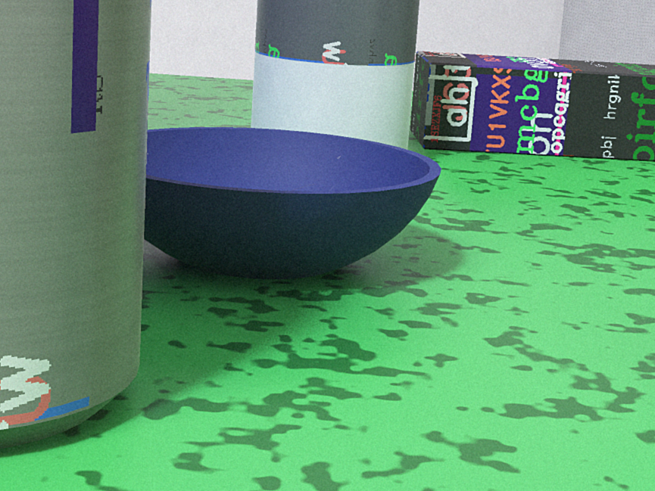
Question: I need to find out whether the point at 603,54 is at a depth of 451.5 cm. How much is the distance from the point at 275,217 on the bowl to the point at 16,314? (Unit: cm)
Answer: Somewhere around 10.8 cm.

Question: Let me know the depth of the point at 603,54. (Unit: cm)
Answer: Roughly 433 cm from the viewpoint.

